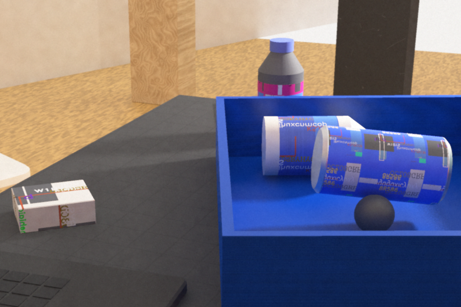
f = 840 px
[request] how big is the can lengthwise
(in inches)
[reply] Around 5.1 in
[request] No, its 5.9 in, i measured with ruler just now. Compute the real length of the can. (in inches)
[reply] 5.9 in
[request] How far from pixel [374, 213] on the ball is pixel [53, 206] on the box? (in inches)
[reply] Around 13.9 in
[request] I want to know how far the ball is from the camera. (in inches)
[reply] Around 35.4 in
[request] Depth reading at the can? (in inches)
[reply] Around 35.6 in
